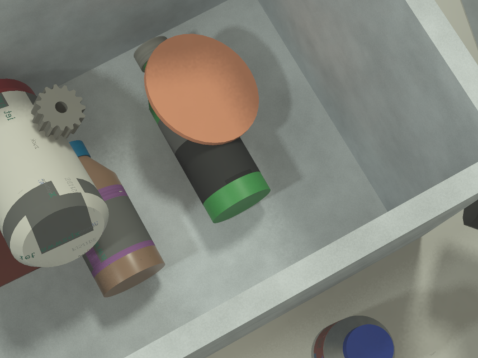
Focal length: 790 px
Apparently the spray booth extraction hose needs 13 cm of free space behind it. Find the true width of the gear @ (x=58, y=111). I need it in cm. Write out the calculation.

Distance: about 51.6 cm
Edge pixels: (35, 100), (80, 123)
Apparent span = sqrt((80 - 35)^2 + (123 - 100)^2) = 51 px
Real span = distance * apparent span / focal length = 51.6 * 51 / 790 = 3.3 cm
